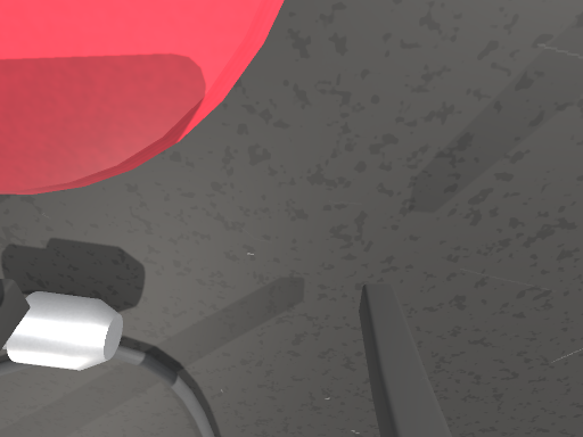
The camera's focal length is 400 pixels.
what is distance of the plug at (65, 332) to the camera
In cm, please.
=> Measured from the camera, the plug at (65, 332) is 11 centimeters away.
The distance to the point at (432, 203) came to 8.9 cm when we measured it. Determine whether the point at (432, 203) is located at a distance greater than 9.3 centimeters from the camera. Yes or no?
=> No
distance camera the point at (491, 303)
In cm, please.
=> The range from the camera to the point at (491, 303) is 10.8 centimeters.
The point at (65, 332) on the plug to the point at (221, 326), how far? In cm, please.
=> The vector from the point at (65, 332) on the plug to the point at (221, 326) has a length of 4.1 centimeters.
